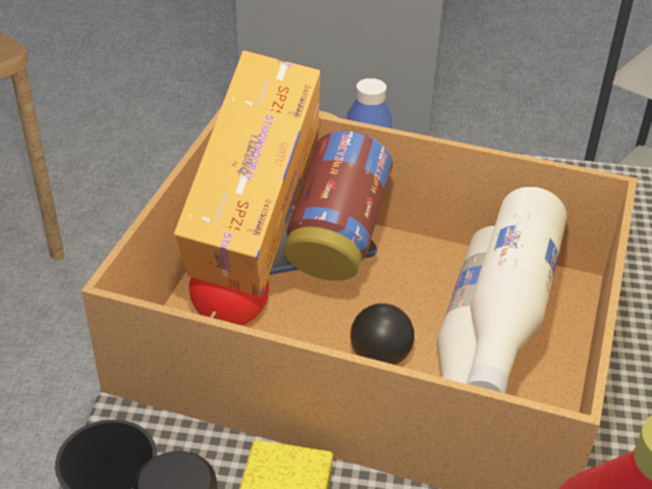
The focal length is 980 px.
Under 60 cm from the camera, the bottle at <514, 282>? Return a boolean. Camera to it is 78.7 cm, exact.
False
